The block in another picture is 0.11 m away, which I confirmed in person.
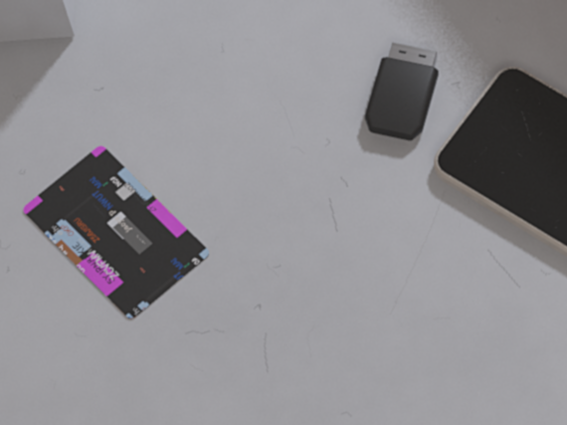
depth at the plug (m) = 1.29
